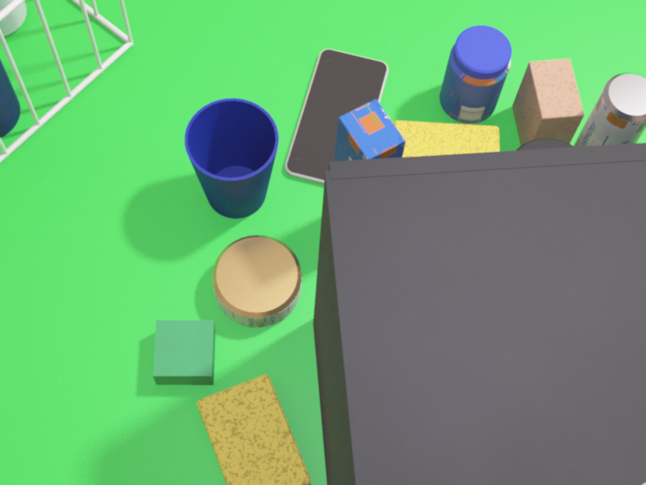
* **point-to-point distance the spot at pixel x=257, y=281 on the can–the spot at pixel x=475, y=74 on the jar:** 0.292 meters
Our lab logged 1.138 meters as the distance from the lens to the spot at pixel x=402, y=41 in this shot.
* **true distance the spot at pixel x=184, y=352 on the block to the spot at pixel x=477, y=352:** 0.37 meters
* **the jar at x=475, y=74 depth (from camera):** 1.013 meters
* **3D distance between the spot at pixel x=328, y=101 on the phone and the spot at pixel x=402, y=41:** 0.117 meters
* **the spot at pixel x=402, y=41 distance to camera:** 1.138 meters
